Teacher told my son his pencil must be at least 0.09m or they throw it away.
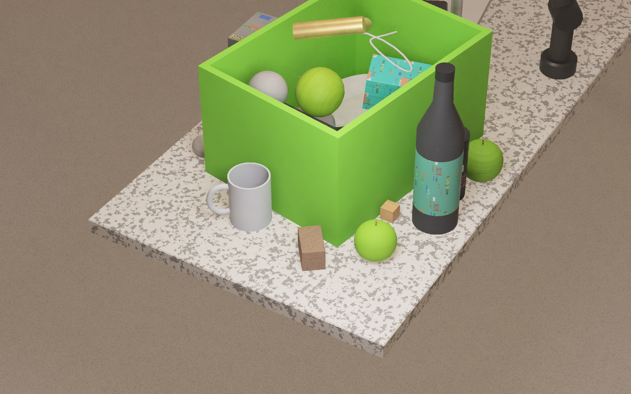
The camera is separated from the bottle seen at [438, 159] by 2.06m.
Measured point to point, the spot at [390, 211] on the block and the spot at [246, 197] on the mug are 0.24m apart.
